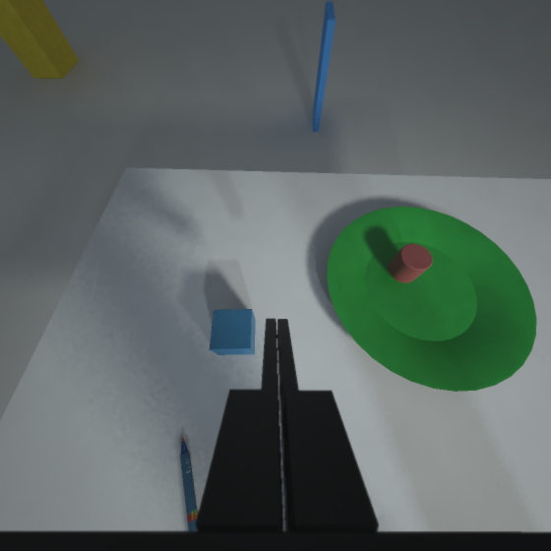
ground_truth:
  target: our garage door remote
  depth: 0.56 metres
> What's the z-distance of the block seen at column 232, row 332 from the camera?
roughly 0.2 metres
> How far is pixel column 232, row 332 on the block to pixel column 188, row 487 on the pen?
roughly 0.12 metres
